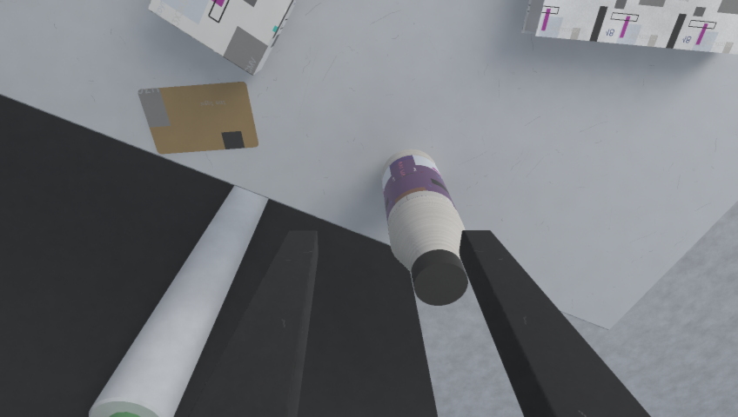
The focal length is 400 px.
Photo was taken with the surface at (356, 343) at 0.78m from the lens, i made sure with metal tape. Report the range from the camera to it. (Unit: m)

0.78m

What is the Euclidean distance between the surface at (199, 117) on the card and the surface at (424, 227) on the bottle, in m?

~0.21m

